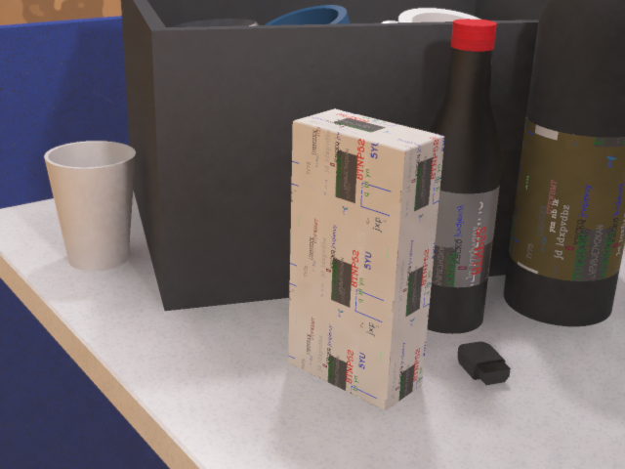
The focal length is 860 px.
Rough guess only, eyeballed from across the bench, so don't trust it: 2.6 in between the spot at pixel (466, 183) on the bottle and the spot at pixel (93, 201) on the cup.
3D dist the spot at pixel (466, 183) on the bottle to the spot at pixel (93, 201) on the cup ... 12.1 in.
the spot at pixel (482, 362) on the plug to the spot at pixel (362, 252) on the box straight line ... 5.2 in.
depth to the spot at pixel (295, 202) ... 22.2 in.
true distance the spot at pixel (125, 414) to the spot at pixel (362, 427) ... 6.6 in.
